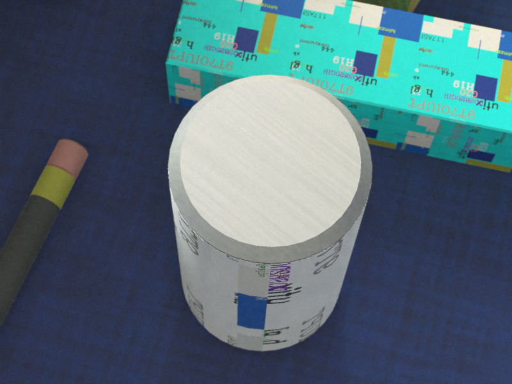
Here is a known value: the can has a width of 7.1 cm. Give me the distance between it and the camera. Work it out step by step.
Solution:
True span = 7.1 cm (from the question)
Edge pixels: (175, 224), (366, 199)
Span in pixels = √((366 - 175)² + (224 - 199)²) = 193 px
Focal length ≈ 1170 px
Depth = focal length · true span / span in pixels = 1170 · 7.1 / 193 = 43.0 cm
